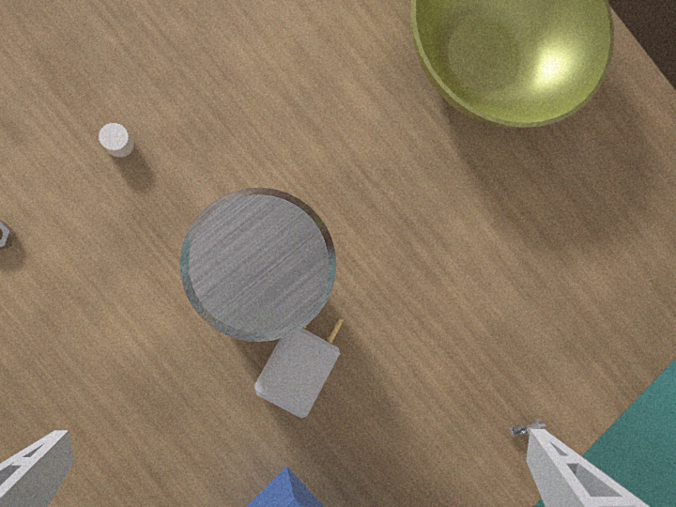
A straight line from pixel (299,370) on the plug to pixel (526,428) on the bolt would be 6 inches long.
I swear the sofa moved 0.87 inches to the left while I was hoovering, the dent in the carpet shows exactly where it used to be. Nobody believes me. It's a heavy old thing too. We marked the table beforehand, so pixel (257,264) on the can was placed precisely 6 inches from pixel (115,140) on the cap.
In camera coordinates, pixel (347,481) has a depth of 13 inches.
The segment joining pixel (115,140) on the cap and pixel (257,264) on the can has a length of 6 inches.
